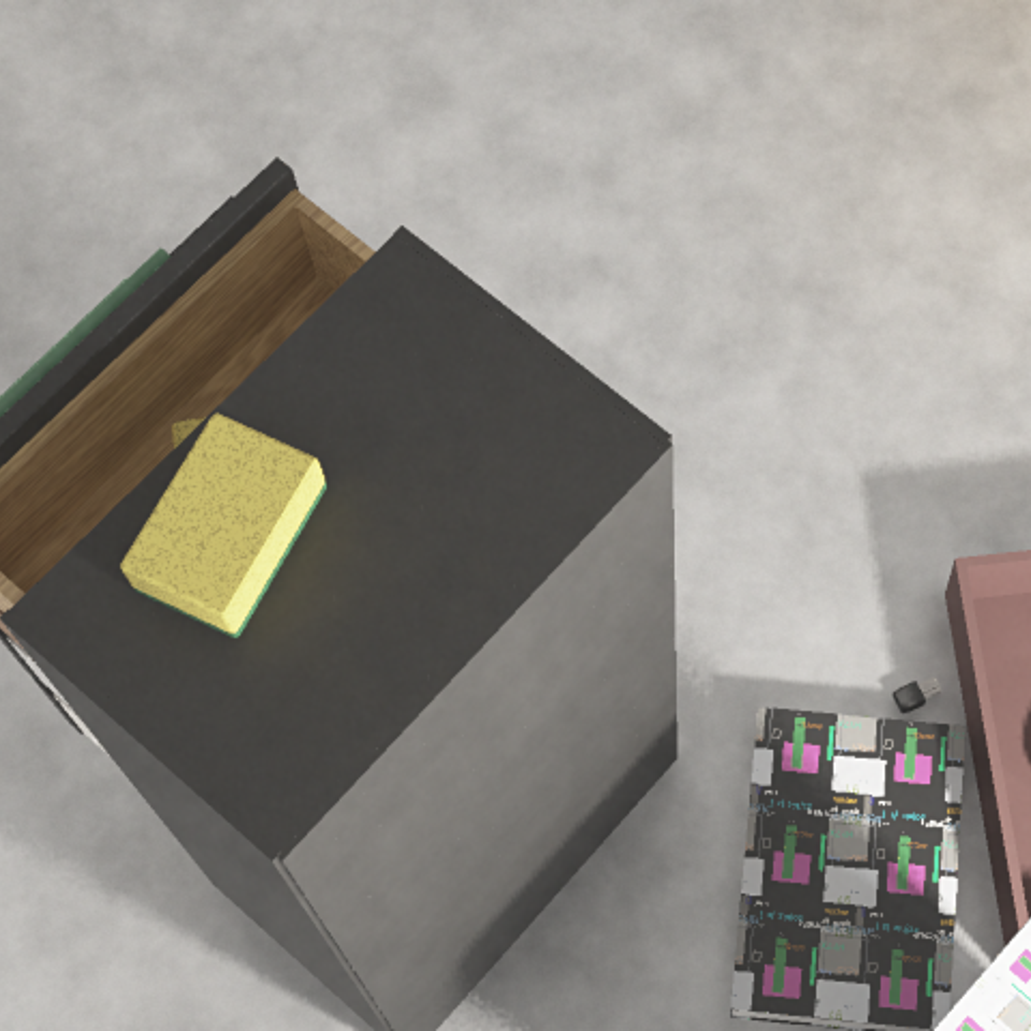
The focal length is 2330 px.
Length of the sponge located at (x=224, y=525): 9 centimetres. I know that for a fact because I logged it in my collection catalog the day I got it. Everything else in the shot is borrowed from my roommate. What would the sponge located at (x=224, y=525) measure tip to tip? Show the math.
Actual span ≈ 9.0 cm, as given
No estimate is needed, so the answer is 9.0 cm.
